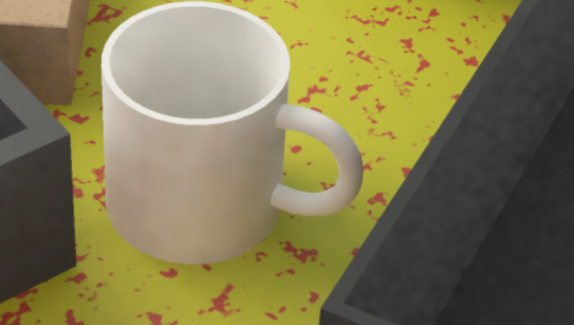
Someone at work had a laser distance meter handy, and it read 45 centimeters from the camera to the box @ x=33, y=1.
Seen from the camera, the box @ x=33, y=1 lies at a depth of 45 centimeters.
